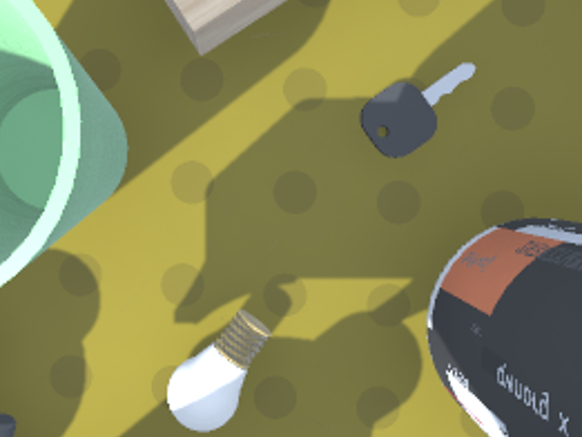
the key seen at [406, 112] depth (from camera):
21.3 cm
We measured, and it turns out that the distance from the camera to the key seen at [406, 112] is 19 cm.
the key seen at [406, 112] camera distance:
19 cm
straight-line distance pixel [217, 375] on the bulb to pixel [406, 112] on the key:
9.6 cm
